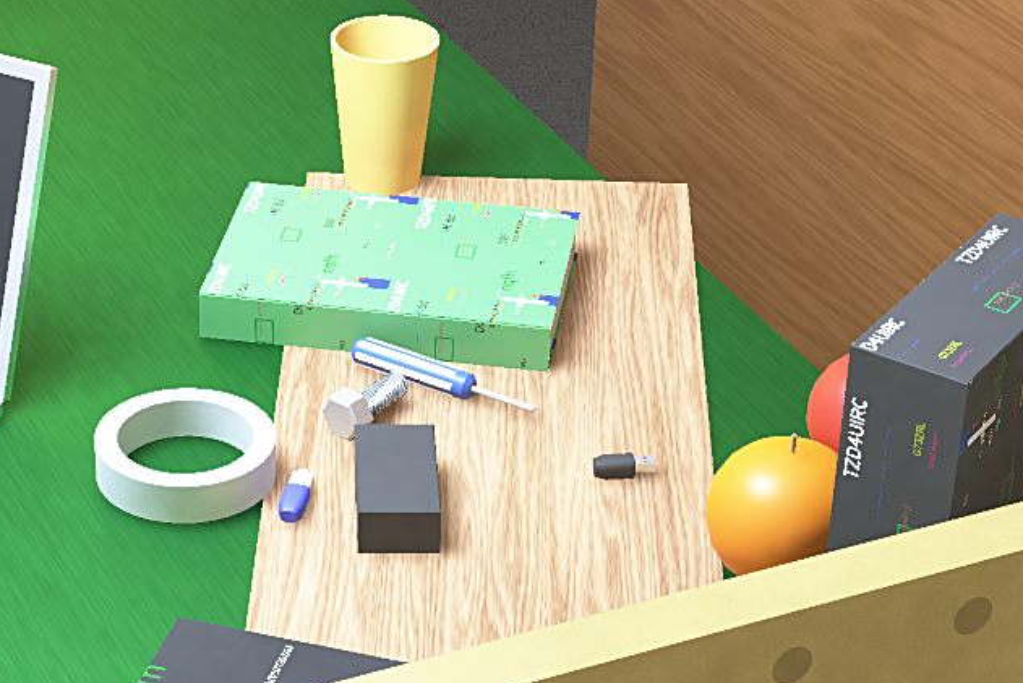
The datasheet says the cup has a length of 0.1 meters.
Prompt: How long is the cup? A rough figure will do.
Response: 0.1 meters

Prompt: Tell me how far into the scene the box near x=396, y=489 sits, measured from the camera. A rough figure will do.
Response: 1.4 meters

